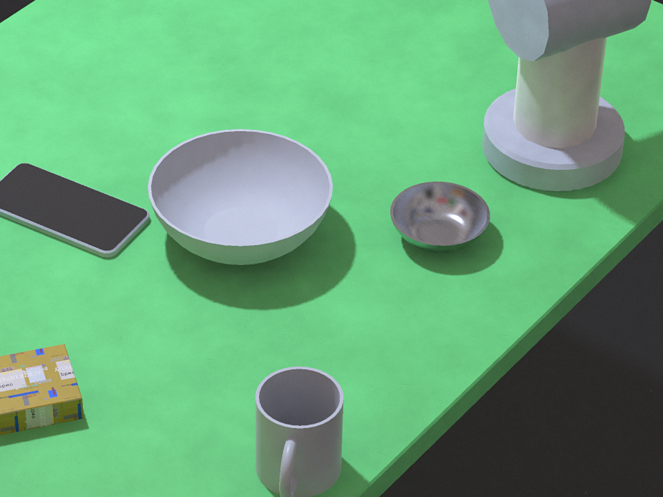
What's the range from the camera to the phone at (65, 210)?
approx. 2.3m
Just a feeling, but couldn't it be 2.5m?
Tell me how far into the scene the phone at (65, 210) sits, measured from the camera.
approx. 2.3m
